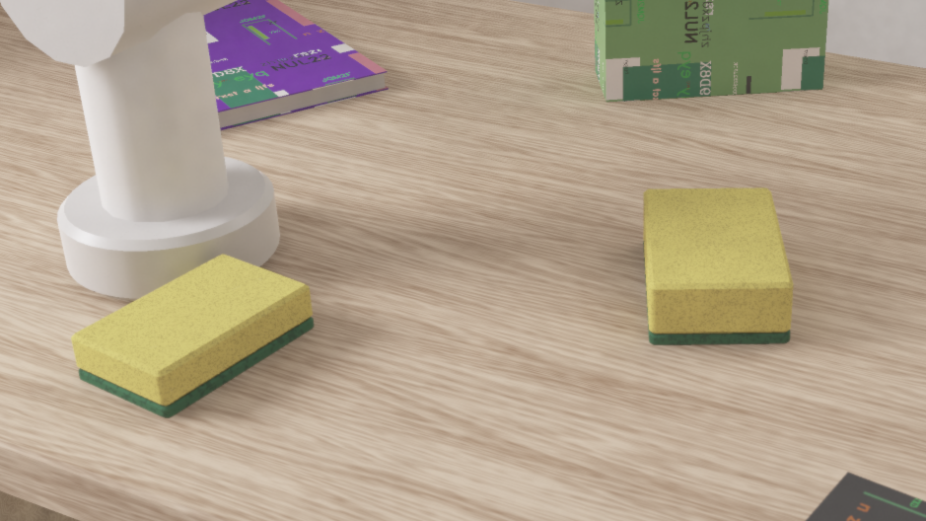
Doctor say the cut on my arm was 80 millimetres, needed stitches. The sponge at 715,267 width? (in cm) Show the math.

Distance ≈ 68.1 cm
Endpoints: (645, 267), (788, 265)
Size in pixels = √((788 - 645)² + (267 - 265)²) = 143 px
Focal length ≈ 1430 px
Actual size = distance · size in pixels / focal length = 68.1 · 143 / 1430 = 6.8 cm
